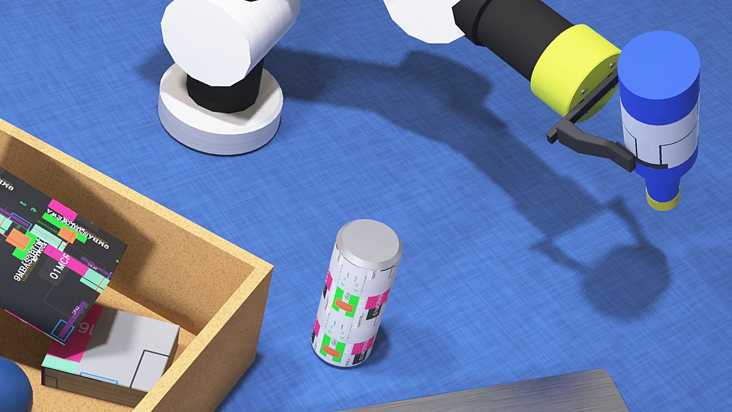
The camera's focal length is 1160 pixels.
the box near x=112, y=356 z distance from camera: 90.6 cm
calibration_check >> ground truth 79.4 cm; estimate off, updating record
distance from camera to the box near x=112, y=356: 79.4 cm
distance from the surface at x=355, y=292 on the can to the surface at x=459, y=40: 45.2 cm
